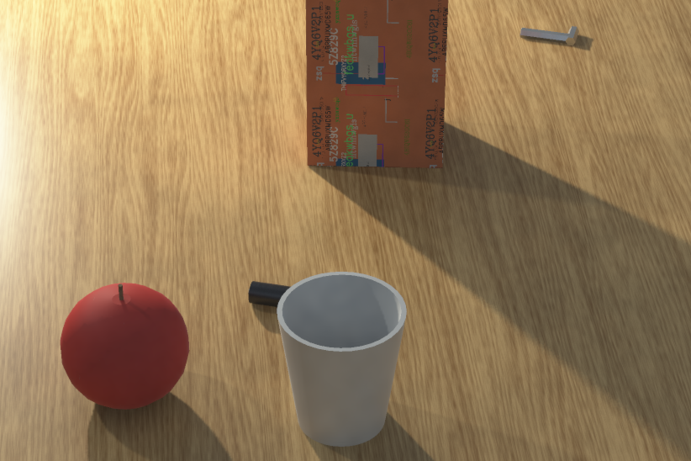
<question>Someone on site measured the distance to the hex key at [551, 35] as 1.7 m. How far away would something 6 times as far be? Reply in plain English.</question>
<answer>That would be 10.2 m.</answer>
